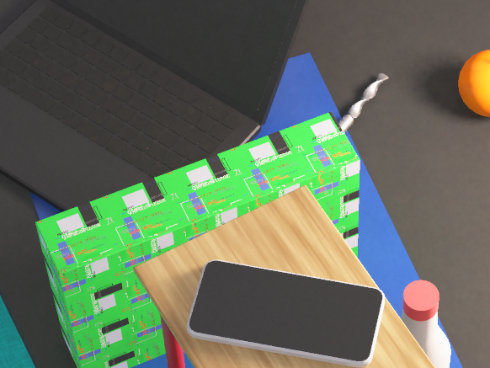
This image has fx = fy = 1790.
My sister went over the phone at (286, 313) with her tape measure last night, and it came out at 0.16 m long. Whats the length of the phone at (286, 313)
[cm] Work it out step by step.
Real span = 16.0 cm (from the question)
So the length is 16.0 cm.
